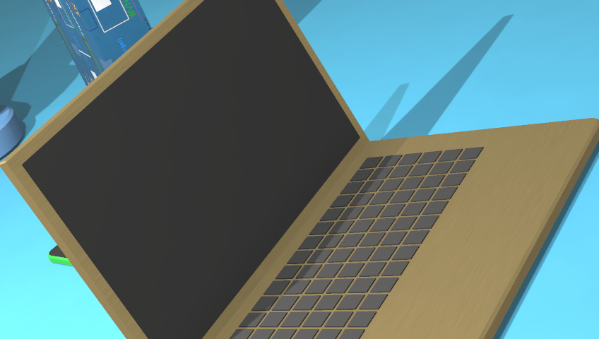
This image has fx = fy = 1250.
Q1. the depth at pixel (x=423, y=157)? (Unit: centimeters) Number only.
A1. 102.7

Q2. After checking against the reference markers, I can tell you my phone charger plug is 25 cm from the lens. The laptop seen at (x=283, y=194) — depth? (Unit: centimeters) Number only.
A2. 99.9

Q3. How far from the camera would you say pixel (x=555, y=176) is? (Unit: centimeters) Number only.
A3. 92.1

